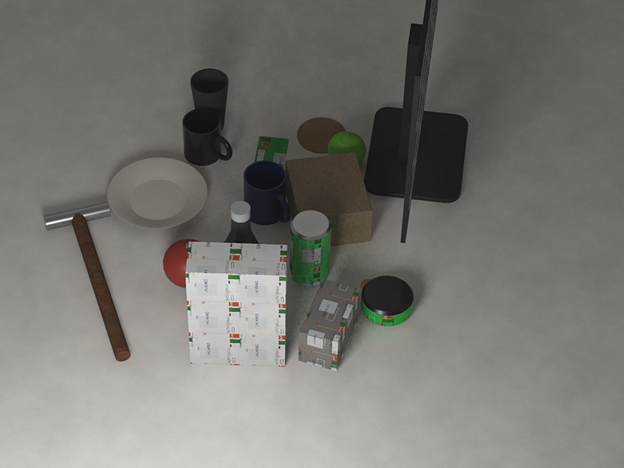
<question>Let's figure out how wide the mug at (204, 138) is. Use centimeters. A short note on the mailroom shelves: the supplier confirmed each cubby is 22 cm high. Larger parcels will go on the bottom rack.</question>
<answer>Approximately 7 cm.</answer>
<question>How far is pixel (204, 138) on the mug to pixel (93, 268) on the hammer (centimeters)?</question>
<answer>Approximately 32 cm.</answer>
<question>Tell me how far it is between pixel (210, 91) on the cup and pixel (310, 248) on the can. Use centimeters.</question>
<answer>Approximately 45 cm.</answer>
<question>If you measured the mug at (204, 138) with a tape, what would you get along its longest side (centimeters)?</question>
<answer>Approximately 10 cm.</answer>
